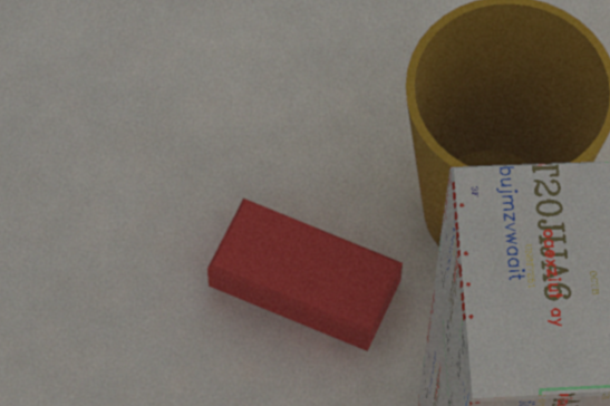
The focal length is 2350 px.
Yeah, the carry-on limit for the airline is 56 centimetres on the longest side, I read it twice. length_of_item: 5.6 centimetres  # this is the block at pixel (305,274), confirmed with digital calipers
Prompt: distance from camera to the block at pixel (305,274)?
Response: 73.1 centimetres.

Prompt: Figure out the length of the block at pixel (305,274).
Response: 5.6 centimetres.

